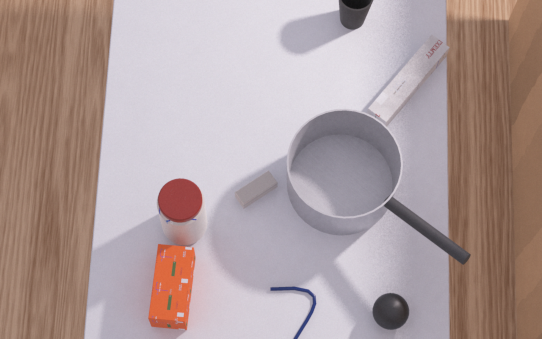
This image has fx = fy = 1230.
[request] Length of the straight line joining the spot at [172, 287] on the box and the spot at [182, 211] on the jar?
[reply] The distance is about 0.14m.
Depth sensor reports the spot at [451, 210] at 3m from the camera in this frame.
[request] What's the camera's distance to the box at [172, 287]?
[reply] That's 2.09m.
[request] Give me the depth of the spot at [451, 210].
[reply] The stated value is 3m.
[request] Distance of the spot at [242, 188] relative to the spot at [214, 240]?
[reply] Straight line: 0.11m.
